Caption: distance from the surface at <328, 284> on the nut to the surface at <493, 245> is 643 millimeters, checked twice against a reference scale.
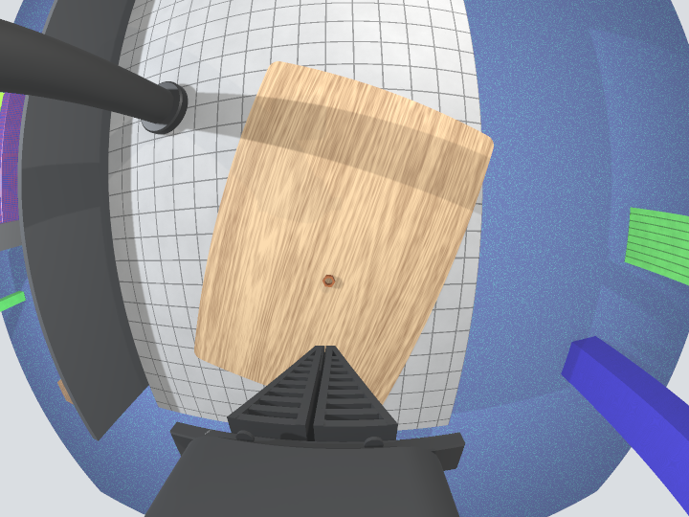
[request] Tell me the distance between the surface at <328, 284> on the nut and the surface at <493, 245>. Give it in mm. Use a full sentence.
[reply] The direct distance between the surface at <328, 284> on the nut and the surface at <493, 245> works out to 643 millimeters.
